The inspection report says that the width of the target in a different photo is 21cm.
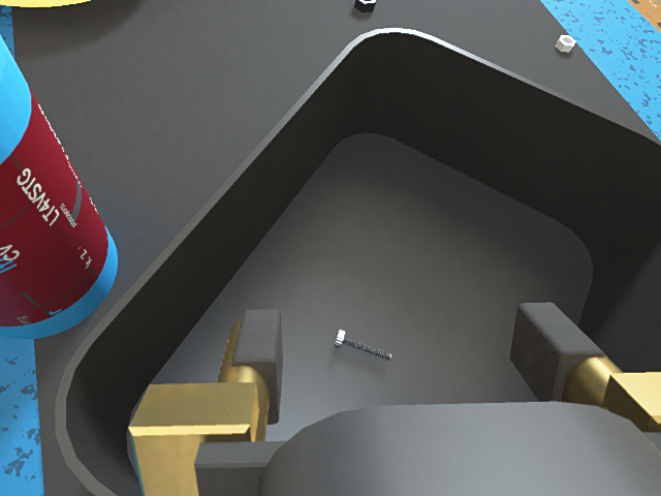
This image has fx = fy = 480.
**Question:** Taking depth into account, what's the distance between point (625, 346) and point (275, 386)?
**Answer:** about 12.7cm

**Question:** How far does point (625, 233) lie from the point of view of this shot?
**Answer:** about 21.4cm

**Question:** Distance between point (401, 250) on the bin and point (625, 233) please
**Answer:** about 9.6cm

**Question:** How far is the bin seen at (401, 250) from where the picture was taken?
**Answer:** about 22.4cm

